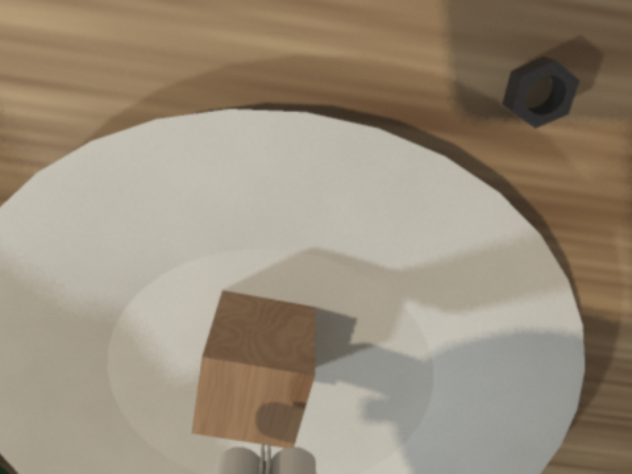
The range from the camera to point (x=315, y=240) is 5 in.
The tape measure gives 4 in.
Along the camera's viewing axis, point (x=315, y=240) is 4 in out.
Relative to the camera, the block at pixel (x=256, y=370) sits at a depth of 4 in.
